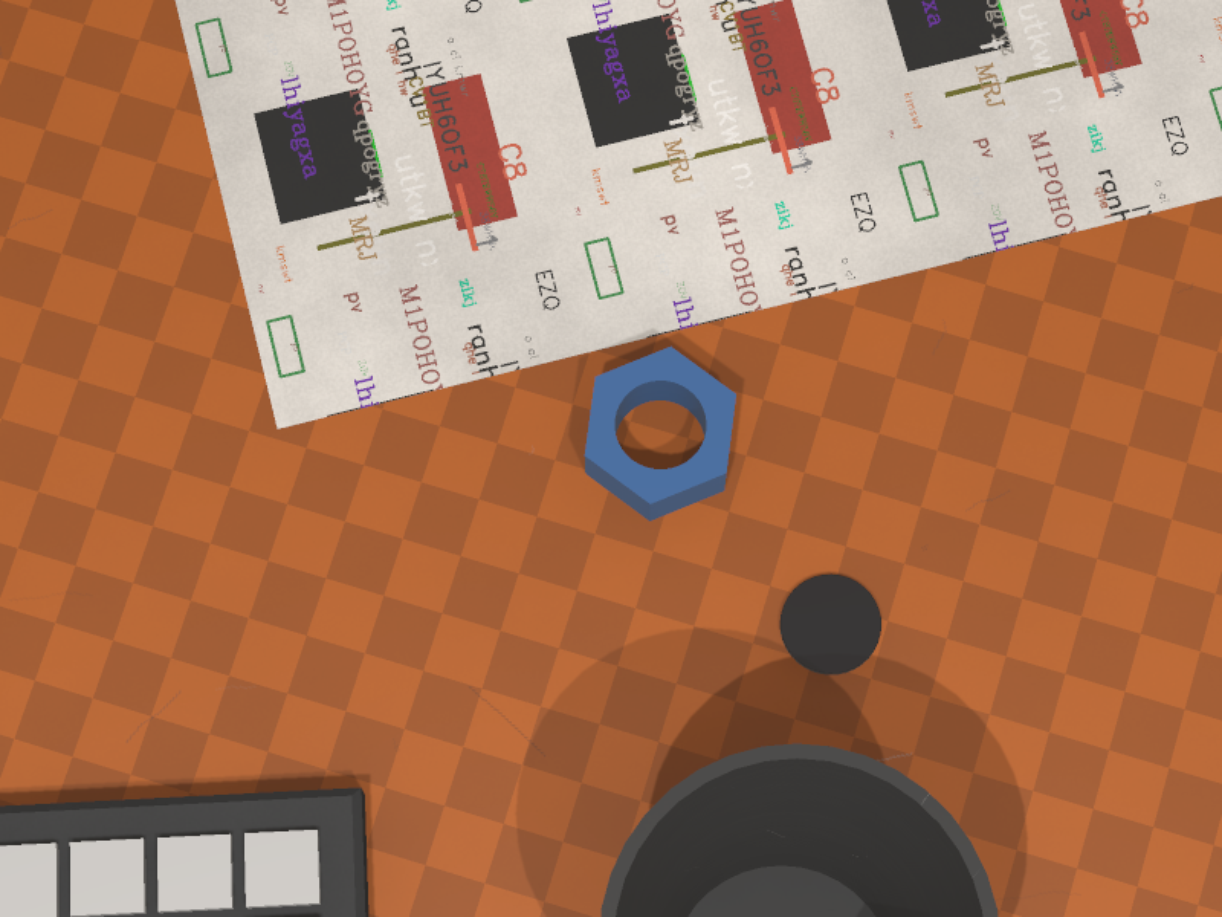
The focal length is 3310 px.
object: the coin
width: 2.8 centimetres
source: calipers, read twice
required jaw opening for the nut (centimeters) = 4
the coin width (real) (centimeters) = 2.8
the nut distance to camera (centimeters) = 93.7
